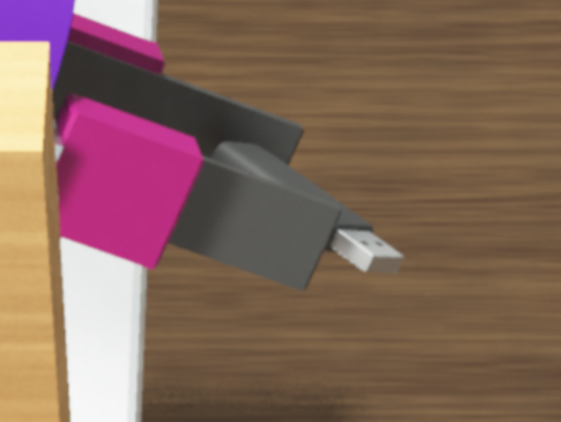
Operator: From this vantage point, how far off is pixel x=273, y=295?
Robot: 2203 millimetres.
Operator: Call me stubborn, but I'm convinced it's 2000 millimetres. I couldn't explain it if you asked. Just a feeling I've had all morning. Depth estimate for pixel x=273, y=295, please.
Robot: 2203 millimetres.
